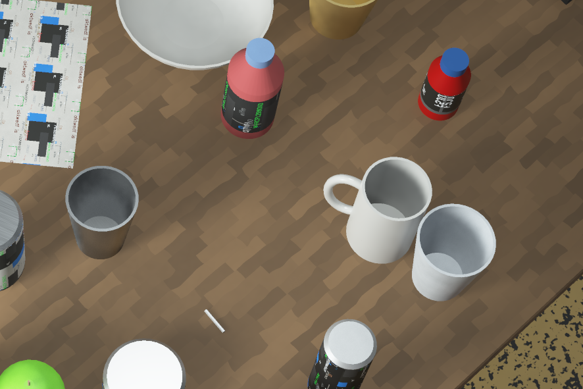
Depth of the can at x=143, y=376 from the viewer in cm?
174cm
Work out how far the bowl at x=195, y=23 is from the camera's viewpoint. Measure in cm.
197cm
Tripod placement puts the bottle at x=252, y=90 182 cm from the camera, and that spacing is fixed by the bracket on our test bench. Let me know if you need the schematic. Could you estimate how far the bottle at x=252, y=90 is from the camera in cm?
182cm
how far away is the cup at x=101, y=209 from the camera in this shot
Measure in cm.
184cm
